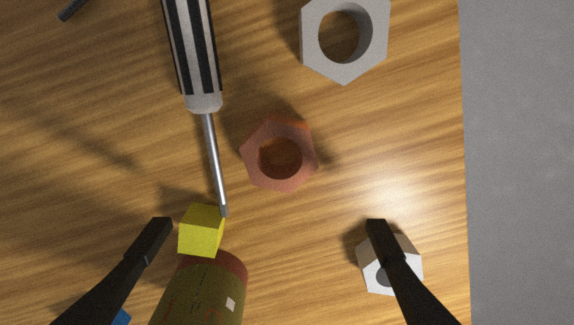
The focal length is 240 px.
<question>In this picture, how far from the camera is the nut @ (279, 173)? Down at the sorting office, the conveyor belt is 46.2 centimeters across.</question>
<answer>14.4 centimeters</answer>
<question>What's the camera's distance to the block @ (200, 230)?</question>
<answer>14.5 centimeters</answer>
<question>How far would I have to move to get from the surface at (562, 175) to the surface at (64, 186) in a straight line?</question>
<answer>142.9 centimeters</answer>
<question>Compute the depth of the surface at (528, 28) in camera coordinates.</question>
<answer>73.9 centimeters</answer>
